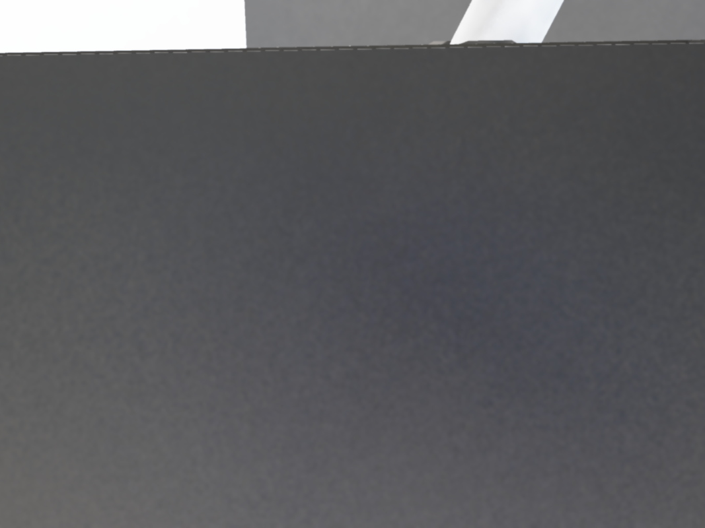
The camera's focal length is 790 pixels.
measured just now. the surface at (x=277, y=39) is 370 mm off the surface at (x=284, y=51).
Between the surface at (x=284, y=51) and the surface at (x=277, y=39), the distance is 370 mm.
